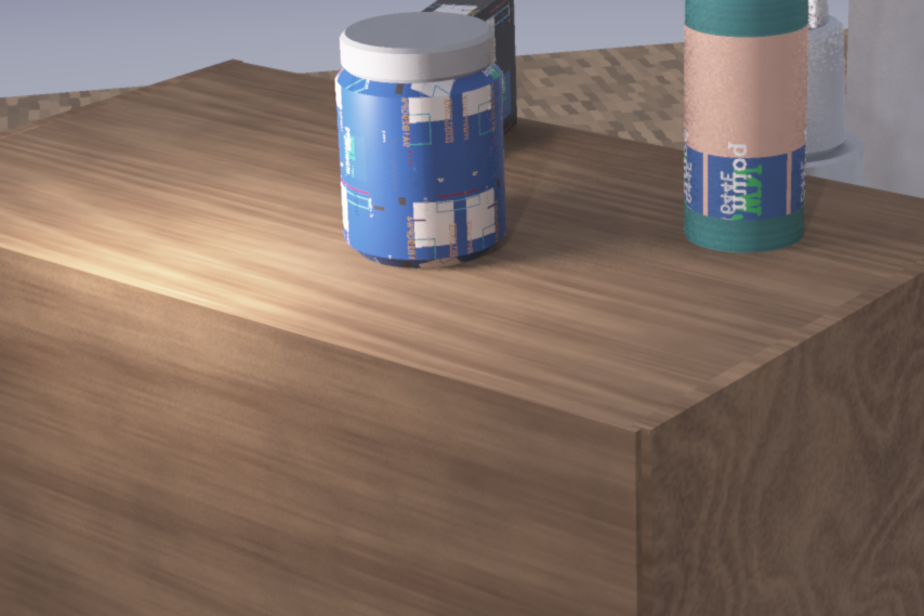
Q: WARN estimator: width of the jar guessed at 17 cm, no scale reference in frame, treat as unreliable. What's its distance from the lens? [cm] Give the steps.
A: Real size ≈ 7.0 cm
Edge pixels: (338, 142), (502, 137)
Size in pixels = sqrt((502 - 338)^2 + (142 - 137)^2) = 164 px
Focal length ≈ 2320 px
Depth = focal length * real size / size in pixels = 2320 * 7.0 / 164 = 99.0 cm
